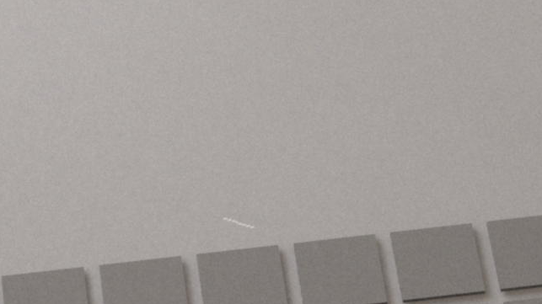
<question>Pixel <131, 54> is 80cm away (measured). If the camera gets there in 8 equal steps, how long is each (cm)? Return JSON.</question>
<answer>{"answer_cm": 10}</answer>
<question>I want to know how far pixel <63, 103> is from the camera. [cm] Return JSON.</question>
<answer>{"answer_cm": 79.1}</answer>
